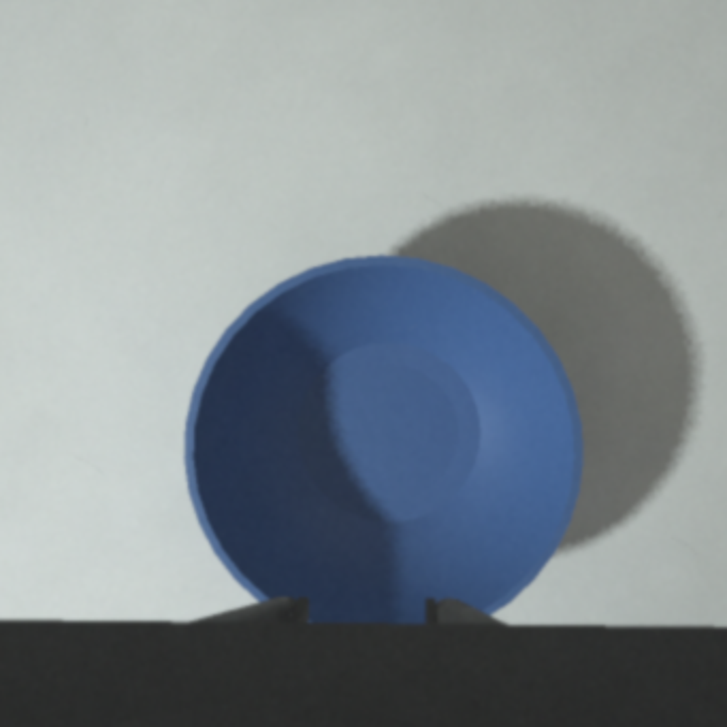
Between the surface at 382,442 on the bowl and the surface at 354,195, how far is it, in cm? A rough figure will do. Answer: 9 centimeters.
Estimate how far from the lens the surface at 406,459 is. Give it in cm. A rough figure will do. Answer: 27 centimeters.
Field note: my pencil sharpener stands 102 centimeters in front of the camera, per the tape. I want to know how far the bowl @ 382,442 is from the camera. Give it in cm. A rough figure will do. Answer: 27 centimeters.
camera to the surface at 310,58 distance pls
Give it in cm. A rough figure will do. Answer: 26 centimeters.
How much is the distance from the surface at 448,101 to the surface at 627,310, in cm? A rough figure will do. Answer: 10 centimeters.
